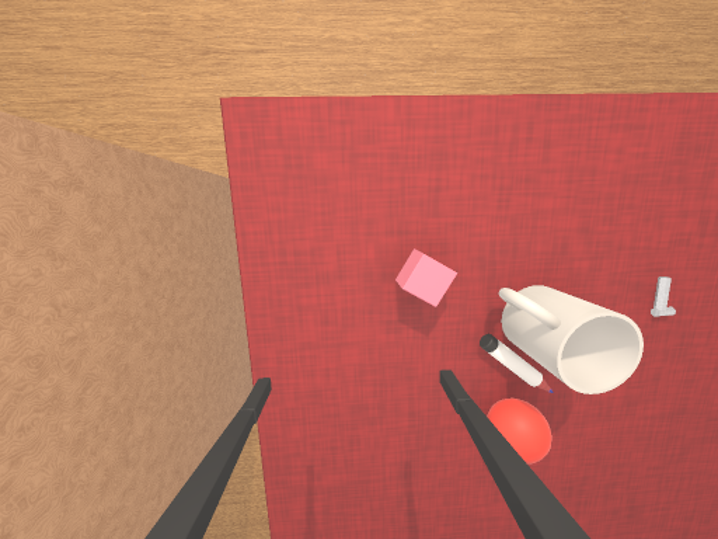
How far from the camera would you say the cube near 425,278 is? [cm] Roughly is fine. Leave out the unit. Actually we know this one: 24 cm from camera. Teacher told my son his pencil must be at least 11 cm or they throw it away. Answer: 24
